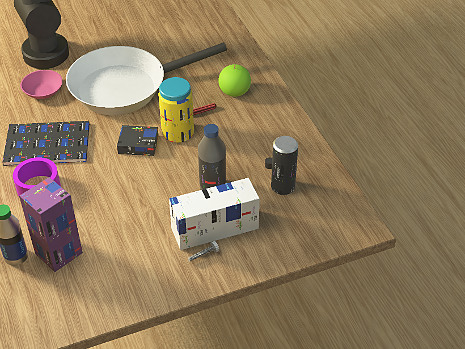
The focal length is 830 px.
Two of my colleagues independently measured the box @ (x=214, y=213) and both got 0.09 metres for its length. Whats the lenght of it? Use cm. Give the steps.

Actual span ~ 9.0 cm (from the question)
So the length is 9.0 cm.
